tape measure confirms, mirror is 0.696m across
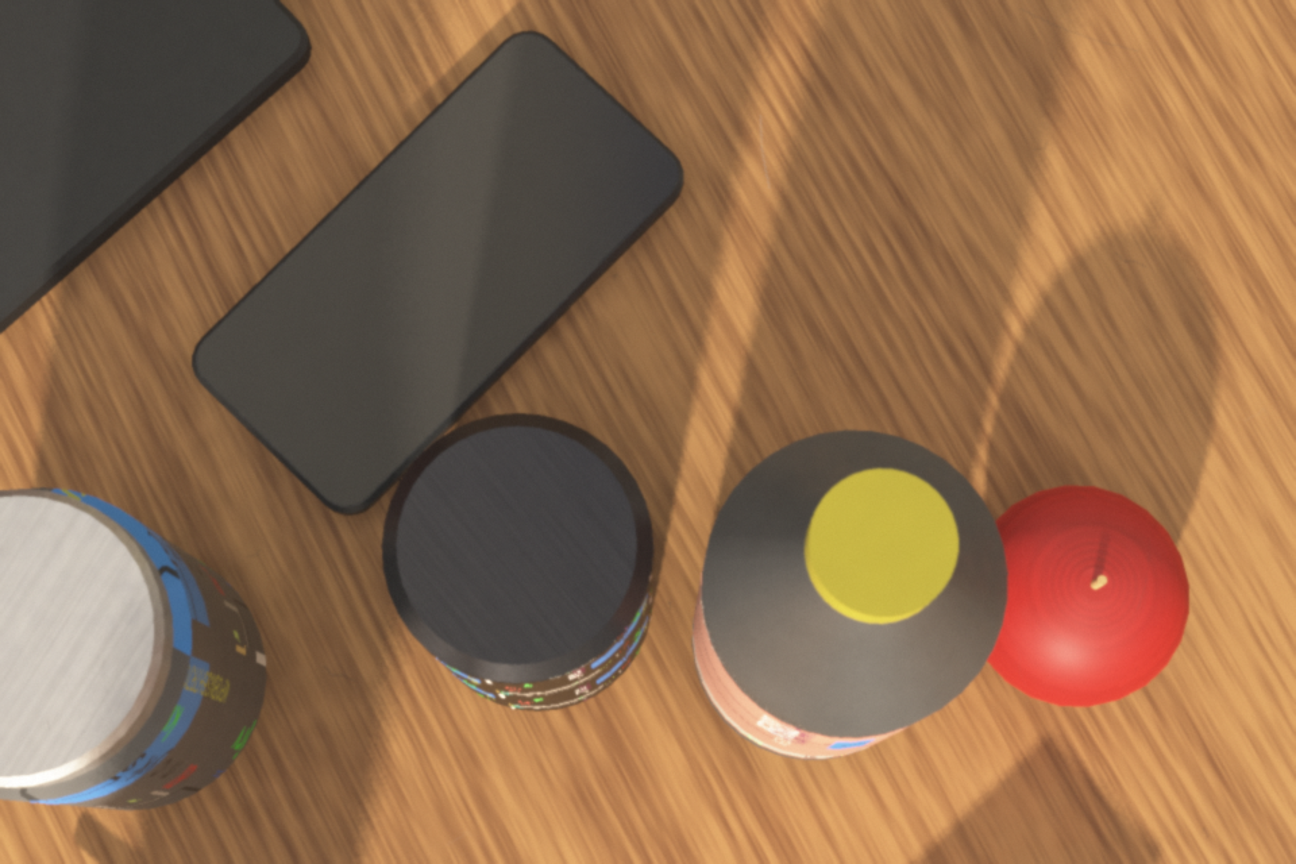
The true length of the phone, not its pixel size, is 0.146m.
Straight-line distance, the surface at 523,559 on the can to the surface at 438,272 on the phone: 0.154m.
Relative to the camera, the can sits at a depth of 0.578m.
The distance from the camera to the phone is 0.707m.
